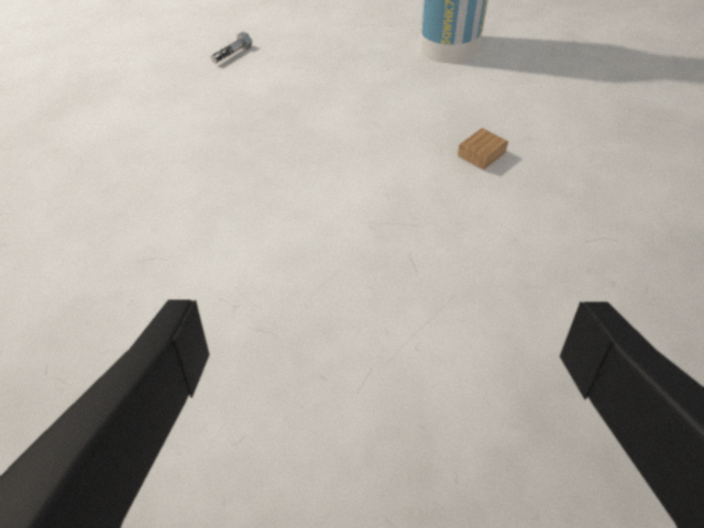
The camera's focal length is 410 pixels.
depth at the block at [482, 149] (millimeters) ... 259
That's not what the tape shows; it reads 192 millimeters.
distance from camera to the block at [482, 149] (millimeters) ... 192
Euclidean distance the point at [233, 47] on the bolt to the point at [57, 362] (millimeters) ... 217
